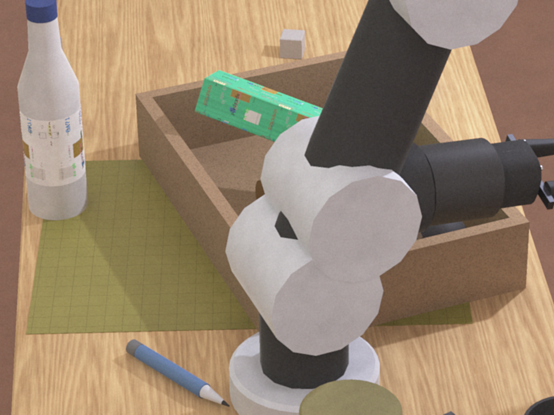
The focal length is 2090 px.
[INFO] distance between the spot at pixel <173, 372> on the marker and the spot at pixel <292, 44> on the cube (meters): 0.6
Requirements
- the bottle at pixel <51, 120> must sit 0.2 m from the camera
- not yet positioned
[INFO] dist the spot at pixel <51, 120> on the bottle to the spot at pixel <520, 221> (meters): 0.5
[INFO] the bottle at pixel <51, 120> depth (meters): 2
